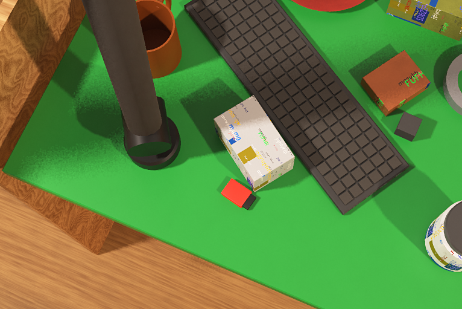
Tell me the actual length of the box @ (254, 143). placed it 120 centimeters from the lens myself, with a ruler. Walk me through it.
Distance ≈ 120.0 cm (your figure)
Edge pixels: (231, 107), (277, 178)
Apparent size = √((277 − 231)² + (178 − 107)²) = 85 px
Focal length ≈ 770 px
True size = distance × apparent size ÷ focal length = 120.0 × 85 ÷ 770 = 13.2 cm
